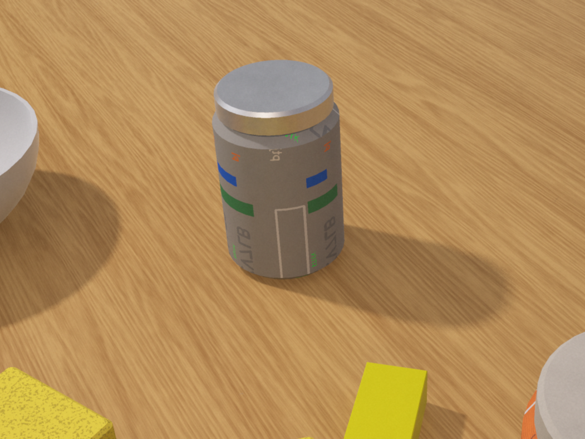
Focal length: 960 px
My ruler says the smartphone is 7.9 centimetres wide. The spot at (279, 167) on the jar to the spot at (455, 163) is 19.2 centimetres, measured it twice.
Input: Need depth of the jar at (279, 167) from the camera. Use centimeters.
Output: 53.1 centimetres
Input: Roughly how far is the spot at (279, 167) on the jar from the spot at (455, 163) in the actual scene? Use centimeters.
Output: 19.2 centimetres
